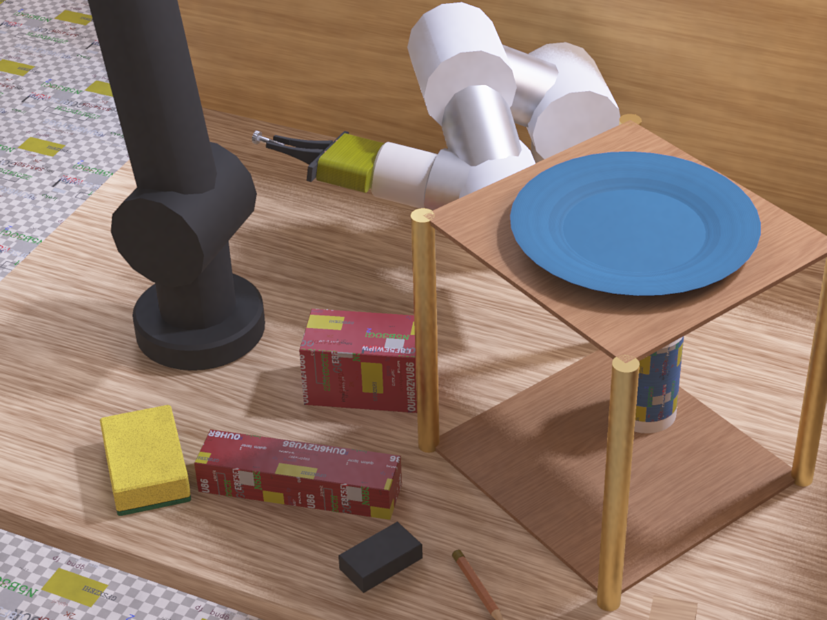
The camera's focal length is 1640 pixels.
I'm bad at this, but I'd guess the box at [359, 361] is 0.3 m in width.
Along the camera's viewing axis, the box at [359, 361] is 1.6 m out.
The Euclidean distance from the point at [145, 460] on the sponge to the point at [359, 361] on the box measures 0.2 m.
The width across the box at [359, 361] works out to 0.1 m.
